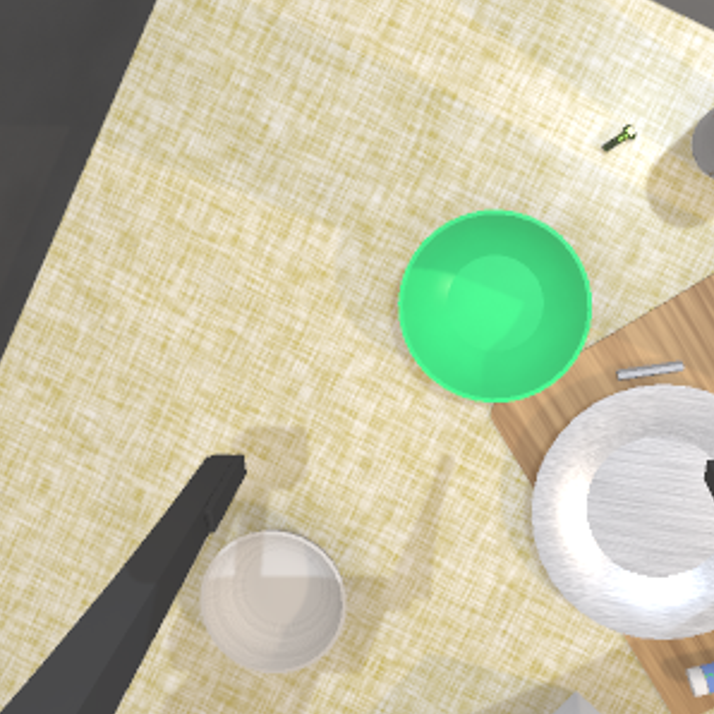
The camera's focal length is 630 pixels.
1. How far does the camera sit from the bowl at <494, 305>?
approx. 42.7 cm
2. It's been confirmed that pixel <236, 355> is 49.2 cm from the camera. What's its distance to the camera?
49.2 cm
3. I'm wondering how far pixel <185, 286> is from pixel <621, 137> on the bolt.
approx. 33.3 cm
